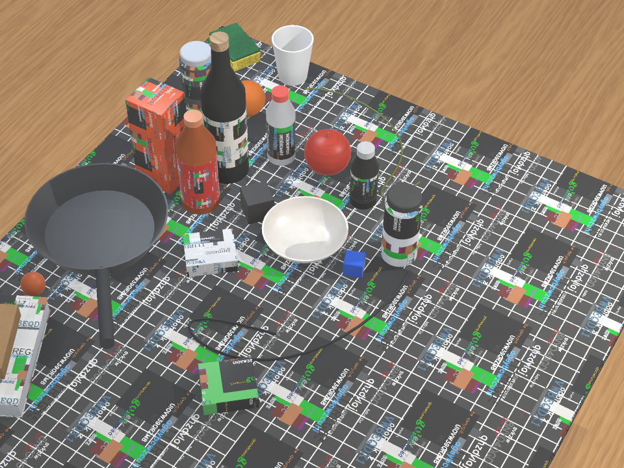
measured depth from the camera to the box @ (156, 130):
1.98 meters
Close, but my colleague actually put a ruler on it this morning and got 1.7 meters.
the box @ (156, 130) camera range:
1.7 meters
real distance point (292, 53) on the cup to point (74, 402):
0.67 meters
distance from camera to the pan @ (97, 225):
1.75 meters
